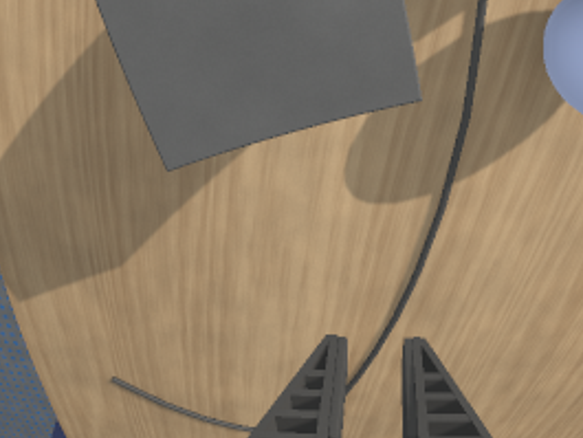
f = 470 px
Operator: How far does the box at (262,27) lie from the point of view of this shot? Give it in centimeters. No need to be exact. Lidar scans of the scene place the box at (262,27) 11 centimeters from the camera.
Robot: 11
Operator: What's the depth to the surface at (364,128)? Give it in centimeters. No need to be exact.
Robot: 20
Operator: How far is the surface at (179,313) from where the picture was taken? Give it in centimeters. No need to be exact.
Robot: 26
